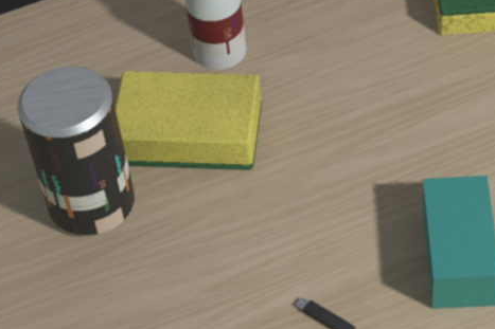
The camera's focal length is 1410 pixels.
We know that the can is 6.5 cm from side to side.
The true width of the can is 6.5 cm.
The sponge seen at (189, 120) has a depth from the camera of 108.8 cm.
